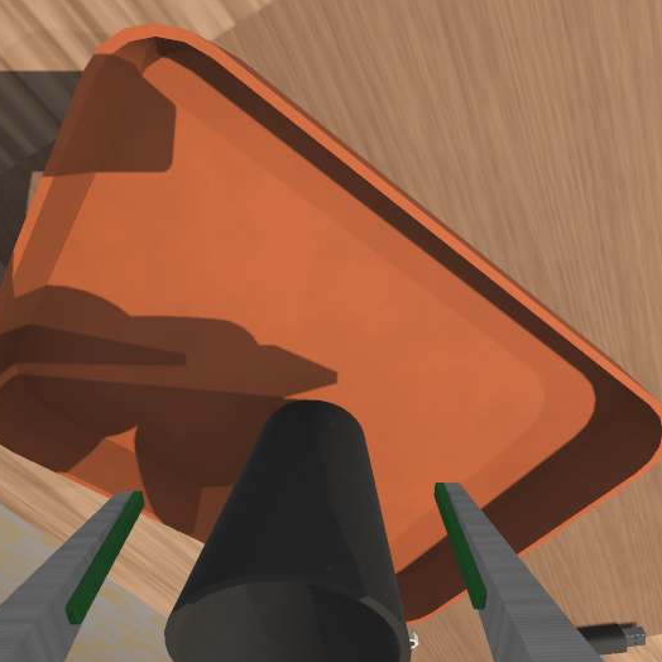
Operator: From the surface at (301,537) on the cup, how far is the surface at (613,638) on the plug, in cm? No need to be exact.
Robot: Roughly 26 cm.
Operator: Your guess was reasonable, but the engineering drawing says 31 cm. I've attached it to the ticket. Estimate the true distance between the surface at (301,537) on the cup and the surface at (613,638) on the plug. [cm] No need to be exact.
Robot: 31 cm.
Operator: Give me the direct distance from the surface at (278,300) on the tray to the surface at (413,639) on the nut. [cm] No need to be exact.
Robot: Roughly 29 cm.
